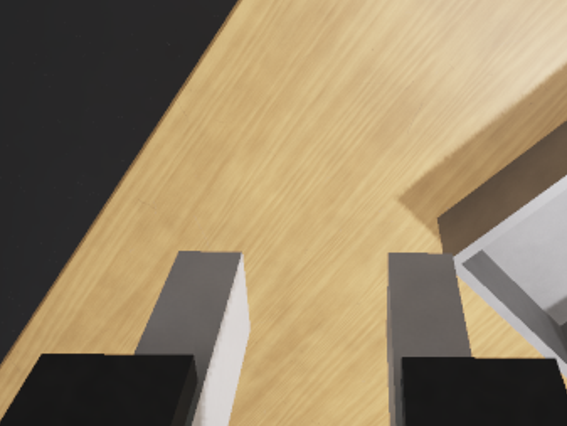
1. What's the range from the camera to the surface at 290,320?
526 millimetres.
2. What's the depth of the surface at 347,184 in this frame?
456 millimetres.
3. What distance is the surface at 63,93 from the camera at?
1201 millimetres.
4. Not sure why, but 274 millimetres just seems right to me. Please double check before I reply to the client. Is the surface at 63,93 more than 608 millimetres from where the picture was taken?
Yes.
